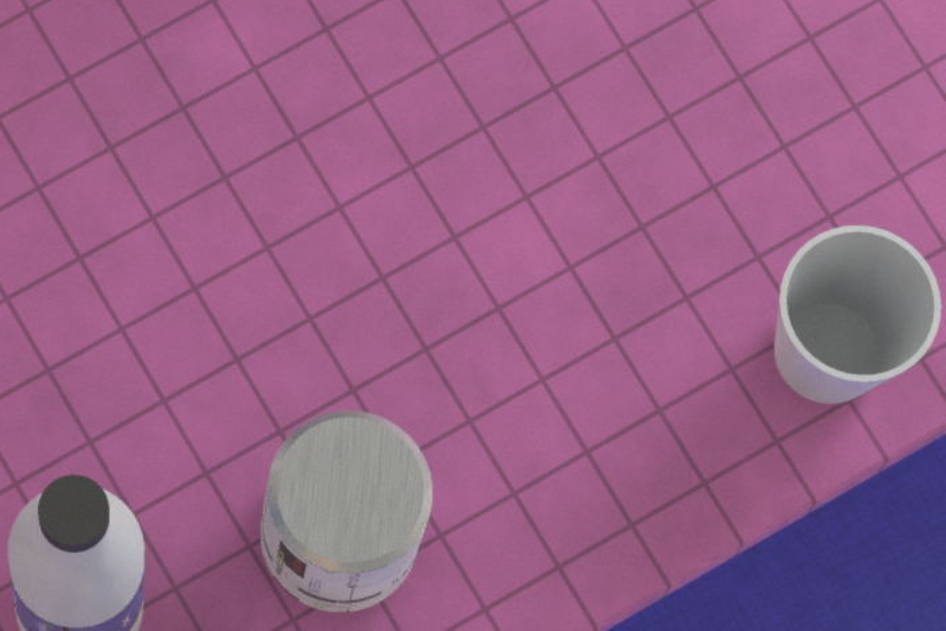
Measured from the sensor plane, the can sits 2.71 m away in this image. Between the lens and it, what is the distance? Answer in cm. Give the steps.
Depth = 271.0 cm (from the question)
No estimate is needed, so the answer is 271.0 cm.
